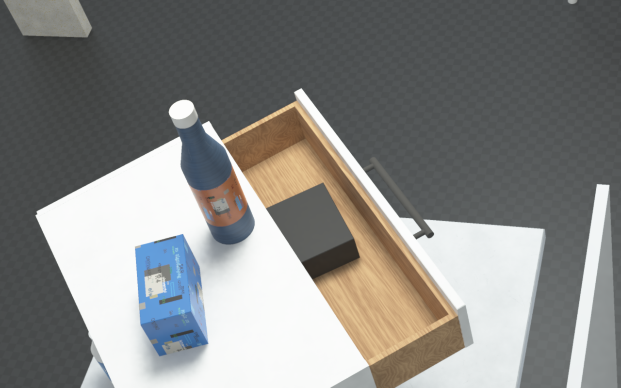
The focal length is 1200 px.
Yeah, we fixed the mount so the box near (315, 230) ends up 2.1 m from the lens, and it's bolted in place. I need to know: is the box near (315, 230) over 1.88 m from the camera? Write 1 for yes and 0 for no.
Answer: 1
